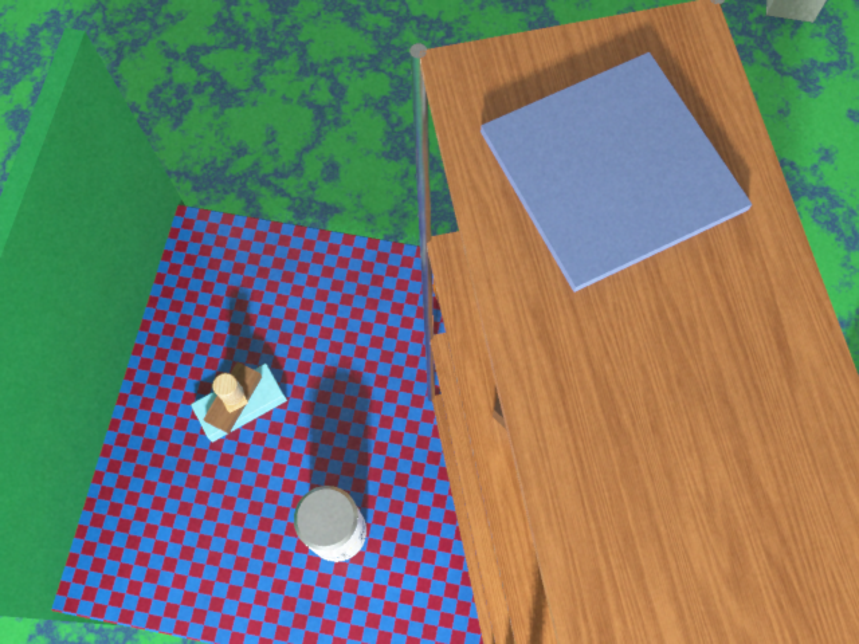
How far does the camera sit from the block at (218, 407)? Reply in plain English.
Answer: The camera is separated from the block at (218, 407) by 107.6cm.
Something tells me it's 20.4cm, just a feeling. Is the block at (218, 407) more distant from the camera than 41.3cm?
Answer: Yes
